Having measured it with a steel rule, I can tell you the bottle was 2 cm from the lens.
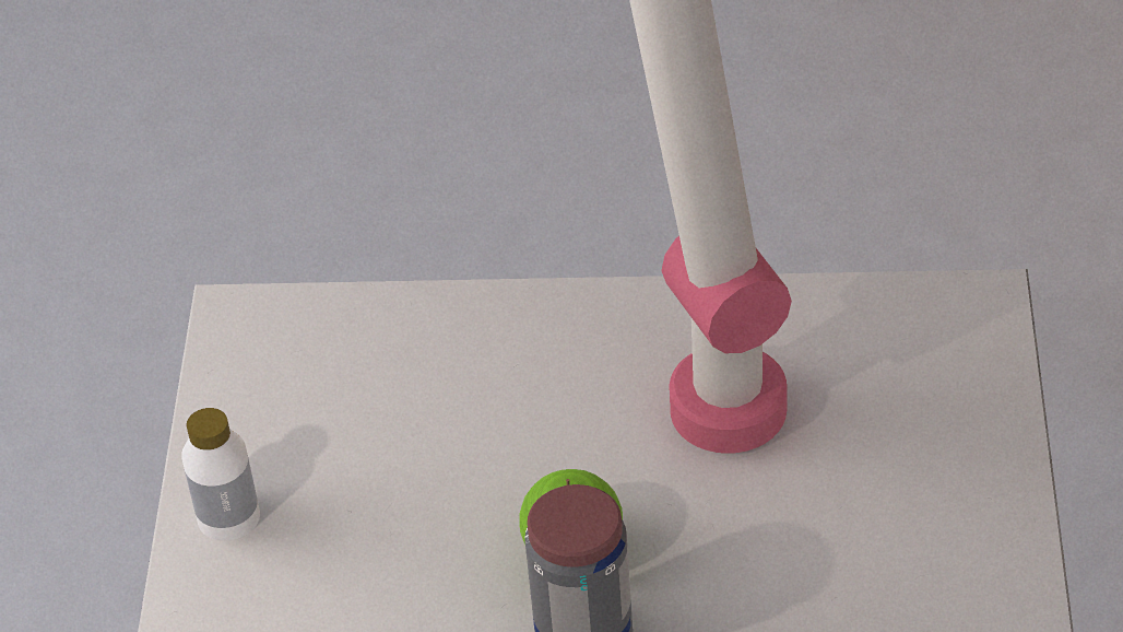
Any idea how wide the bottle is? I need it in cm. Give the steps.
2 cm can't be right, so I'll go by the picture.
Depth ≈ 200.0 cm
Edge pixels: (187, 481), (249, 466)
Apparent size = √((249 - 187)² + (481 - 466)²) = 64 px
Focal length ≈ 2710 px
Real size = depth · apparent size / focal length = 200.0 · 64 / 2710 = 4.7 cm
